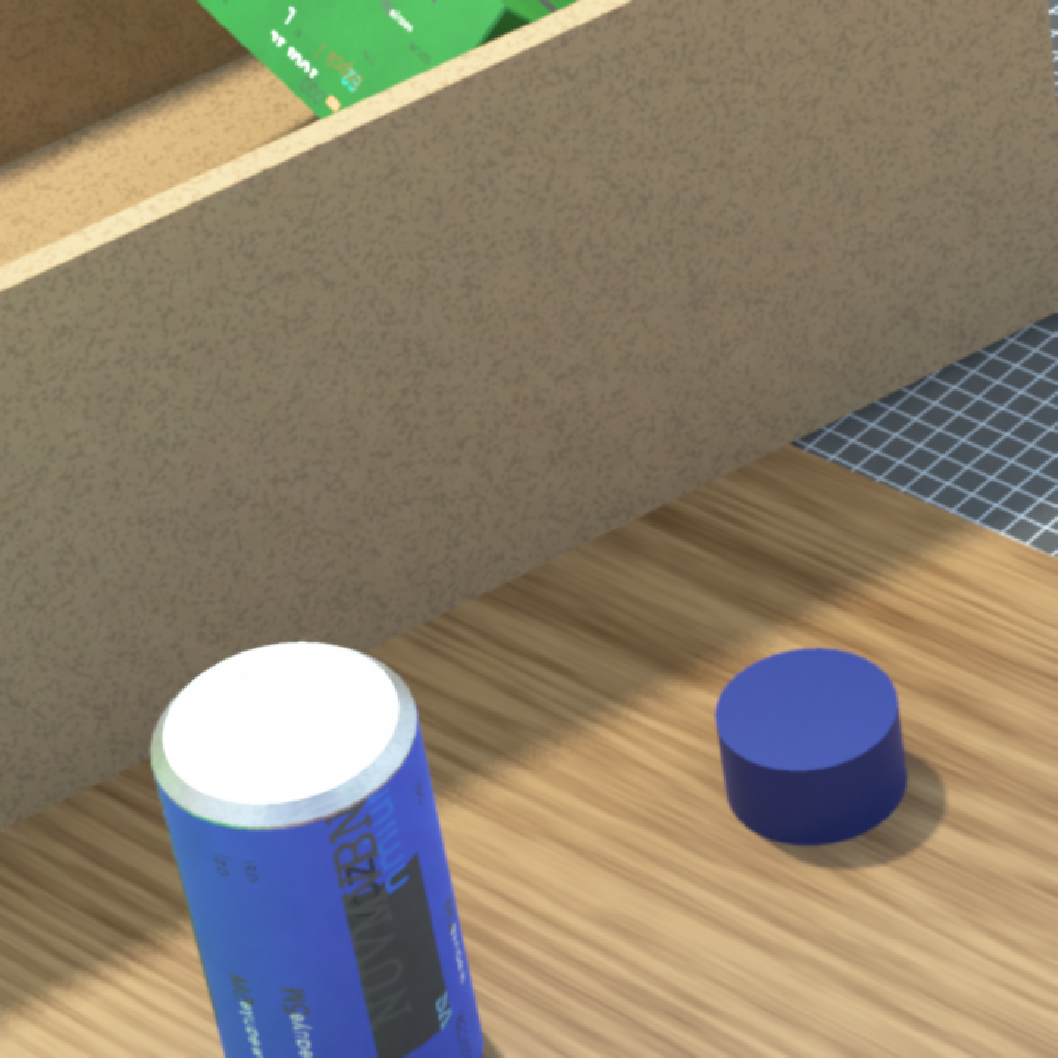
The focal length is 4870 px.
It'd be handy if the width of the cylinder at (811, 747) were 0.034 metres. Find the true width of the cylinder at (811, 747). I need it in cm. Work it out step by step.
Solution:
Depth ≈ 128.9 cm
Edges: (722, 759), (901, 734)
Apparent span = √((901 − 722)² + (759 − 734)²) = 181 px
Actual span = depth × apparent span ÷ focal length = 128.9 × 181 ÷ 4870 = 4.8 cm
